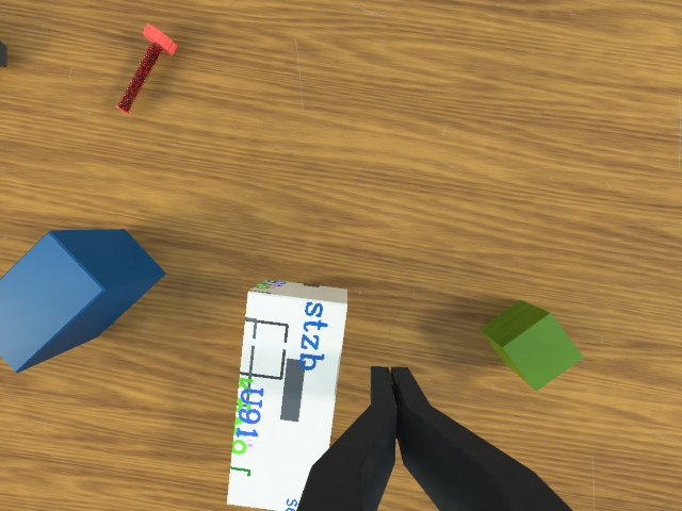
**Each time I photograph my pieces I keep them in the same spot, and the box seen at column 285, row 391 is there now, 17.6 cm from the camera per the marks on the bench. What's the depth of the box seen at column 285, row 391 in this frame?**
17.6 cm

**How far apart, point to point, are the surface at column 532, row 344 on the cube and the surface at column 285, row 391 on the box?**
about 13.6 cm

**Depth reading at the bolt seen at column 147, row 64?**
about 19.2 cm

